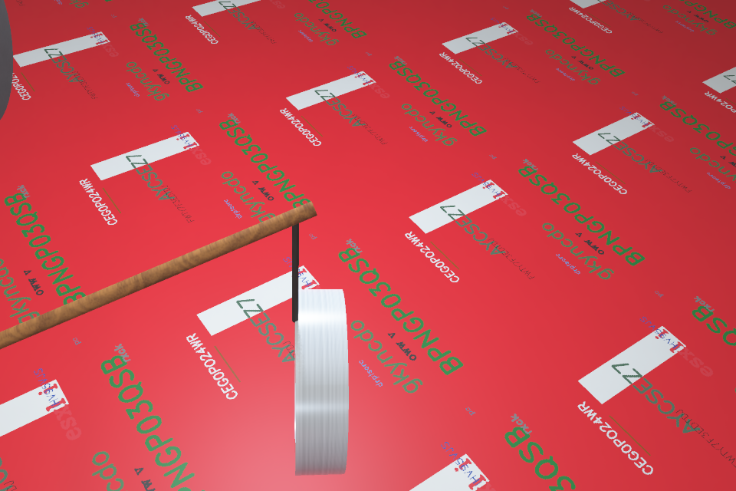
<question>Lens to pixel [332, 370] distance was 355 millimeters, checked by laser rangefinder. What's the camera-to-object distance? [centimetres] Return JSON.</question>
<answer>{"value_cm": 35.5}</answer>
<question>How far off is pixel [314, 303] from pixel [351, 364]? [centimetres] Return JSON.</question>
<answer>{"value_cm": 30.8}</answer>
